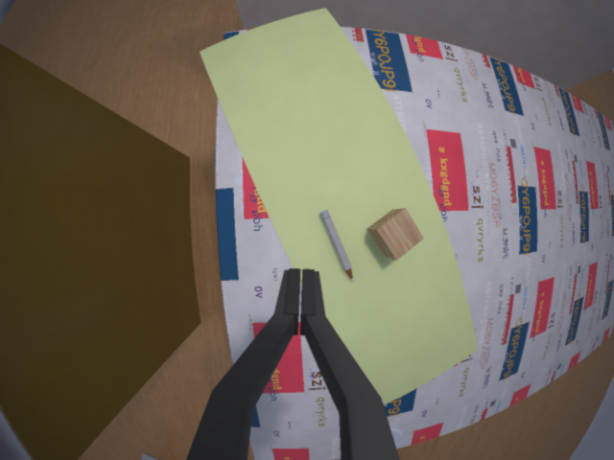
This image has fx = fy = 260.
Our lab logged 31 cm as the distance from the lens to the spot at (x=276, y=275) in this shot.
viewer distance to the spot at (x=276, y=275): 31 cm
